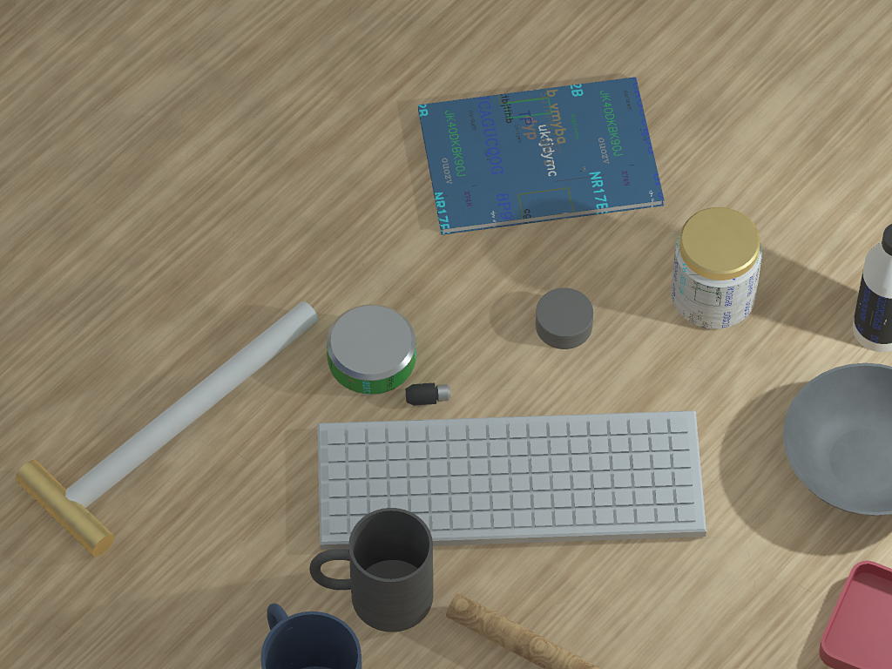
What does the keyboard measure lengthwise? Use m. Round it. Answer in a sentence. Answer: It comes to about 0.4 m.
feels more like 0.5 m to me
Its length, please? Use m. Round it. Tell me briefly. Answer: Roughly 0.4 m.
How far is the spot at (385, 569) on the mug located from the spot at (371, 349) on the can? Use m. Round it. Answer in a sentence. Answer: I get 0.2 m.
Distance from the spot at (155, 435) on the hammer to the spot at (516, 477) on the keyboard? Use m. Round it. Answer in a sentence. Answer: They're about 0.3 m apart.
